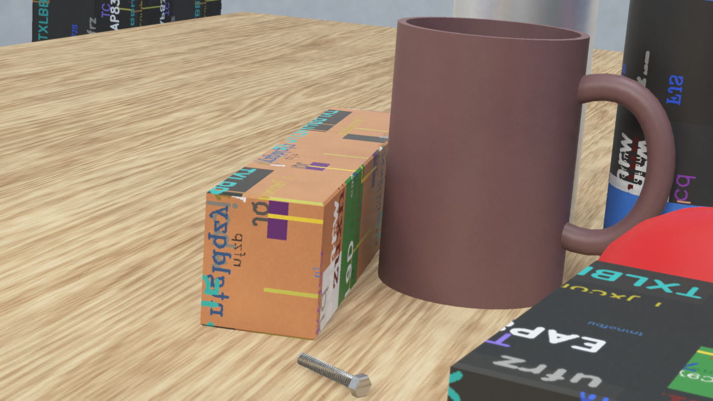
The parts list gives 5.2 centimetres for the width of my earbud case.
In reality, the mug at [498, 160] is 10 centimetres wide.
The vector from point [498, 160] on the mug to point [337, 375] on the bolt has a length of 11 centimetres.
